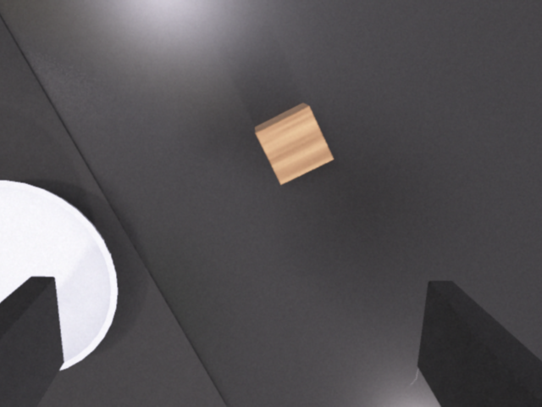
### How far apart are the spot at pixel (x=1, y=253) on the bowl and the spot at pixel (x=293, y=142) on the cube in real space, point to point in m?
0.16 m

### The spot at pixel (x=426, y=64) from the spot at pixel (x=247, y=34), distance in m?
0.085 m

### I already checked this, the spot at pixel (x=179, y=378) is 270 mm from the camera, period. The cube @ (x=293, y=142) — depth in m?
0.214 m

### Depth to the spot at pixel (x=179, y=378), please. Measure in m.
0.27 m

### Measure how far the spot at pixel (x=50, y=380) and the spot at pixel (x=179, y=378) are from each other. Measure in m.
0.182 m

